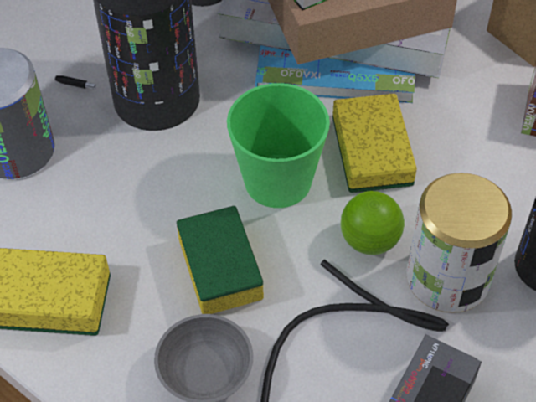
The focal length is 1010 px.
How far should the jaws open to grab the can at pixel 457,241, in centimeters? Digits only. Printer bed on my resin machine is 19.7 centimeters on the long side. 7.1
